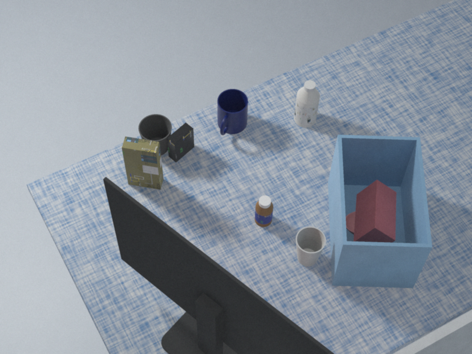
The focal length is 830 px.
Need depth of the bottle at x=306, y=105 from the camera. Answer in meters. 2.21 m.
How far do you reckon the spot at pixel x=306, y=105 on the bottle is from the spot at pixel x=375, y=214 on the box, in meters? Just about 0.4 m.
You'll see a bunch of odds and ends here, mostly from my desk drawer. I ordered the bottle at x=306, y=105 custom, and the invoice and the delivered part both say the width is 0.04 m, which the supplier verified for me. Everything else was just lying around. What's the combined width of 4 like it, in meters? That comes to 0.16 m.
